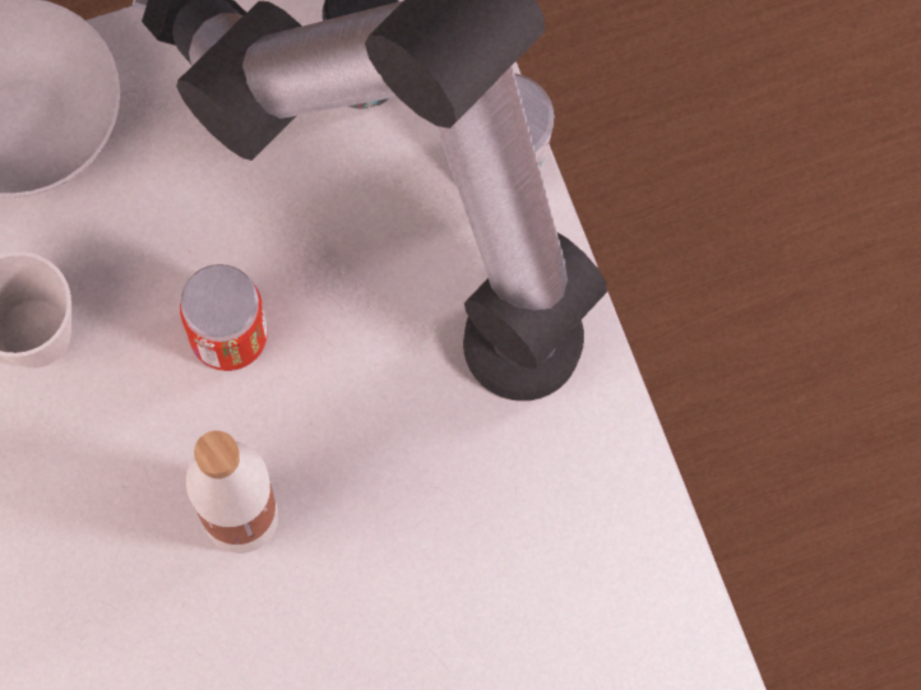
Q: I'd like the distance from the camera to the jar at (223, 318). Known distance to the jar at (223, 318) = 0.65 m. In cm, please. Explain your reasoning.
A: Distance from the camera ≈ 65.0 cm (from the question)
There's nothing to calculate: the depth is 65.0 cm.
